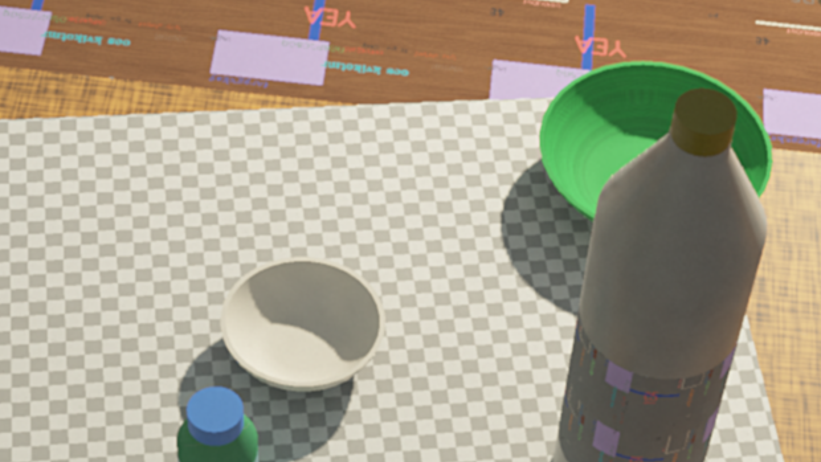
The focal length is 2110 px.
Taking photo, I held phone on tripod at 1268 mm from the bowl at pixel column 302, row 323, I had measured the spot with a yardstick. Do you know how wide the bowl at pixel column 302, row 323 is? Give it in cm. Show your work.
Depth = 126.8 cm (from the question)
Edge pixels: (221, 323), (384, 323)
Apparent span = 384 − 221 = 163 px
True span = depth × apparent span ÷ focal length = 126.8 × 163 ÷ 2110 = 9.8 cm
